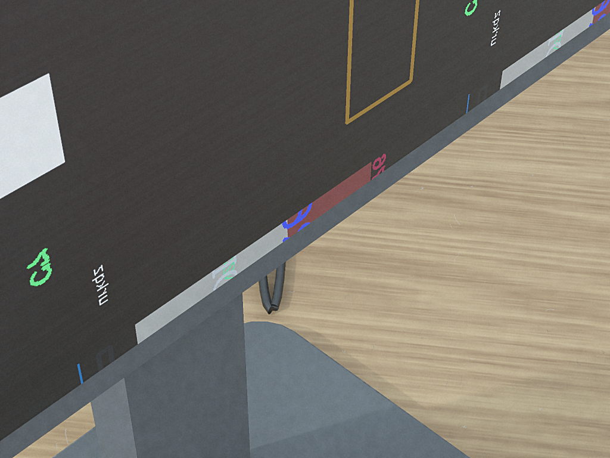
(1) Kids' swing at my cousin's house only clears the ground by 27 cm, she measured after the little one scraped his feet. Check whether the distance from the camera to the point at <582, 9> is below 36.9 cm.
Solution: no
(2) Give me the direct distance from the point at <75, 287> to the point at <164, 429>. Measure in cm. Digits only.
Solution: 10.9
